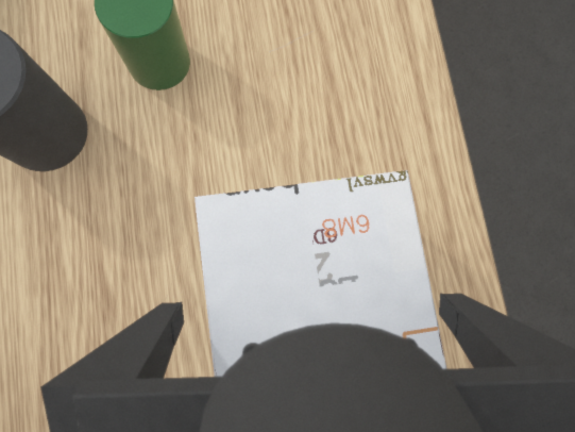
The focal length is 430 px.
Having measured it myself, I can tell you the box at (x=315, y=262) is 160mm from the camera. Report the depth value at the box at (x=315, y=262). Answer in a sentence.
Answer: The box at (x=315, y=262) sits 160mm from the camera.
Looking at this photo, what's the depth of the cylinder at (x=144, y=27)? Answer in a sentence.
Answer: Relative to the camera, the cylinder at (x=144, y=27) sits at a depth of 180mm.
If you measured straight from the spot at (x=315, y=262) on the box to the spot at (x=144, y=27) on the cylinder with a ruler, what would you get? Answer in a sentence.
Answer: The 3D distance between the spot at (x=315, y=262) on the box and the spot at (x=144, y=27) on the cylinder comes to 121mm.
